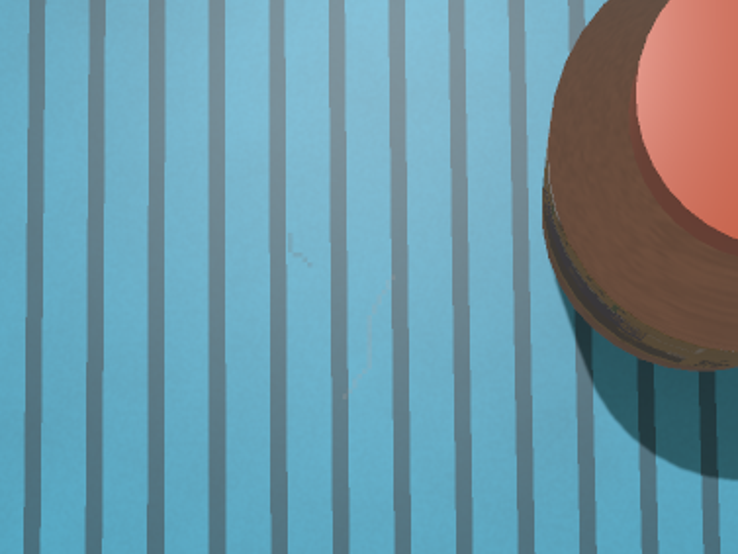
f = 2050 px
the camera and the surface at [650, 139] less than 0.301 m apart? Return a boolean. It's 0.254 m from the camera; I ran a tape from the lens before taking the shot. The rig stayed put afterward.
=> true
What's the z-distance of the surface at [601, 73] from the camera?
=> 0.283 m
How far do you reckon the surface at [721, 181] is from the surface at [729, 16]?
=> 0.021 m
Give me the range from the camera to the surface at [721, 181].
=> 0.253 m
